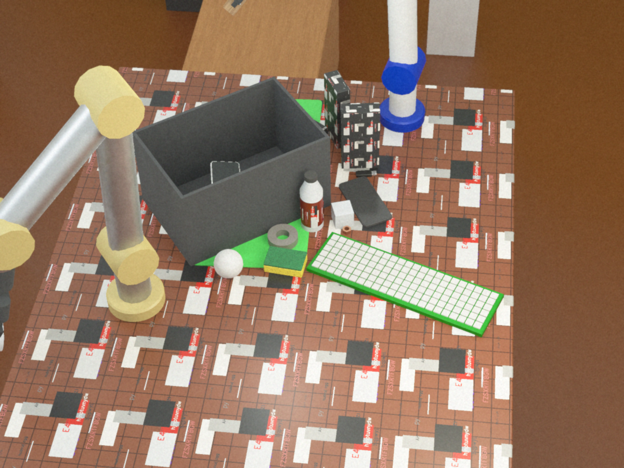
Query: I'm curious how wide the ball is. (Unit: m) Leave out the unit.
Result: 0.06
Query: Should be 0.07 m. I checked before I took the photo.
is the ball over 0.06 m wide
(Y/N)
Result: Y
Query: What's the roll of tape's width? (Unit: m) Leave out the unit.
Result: 0.08
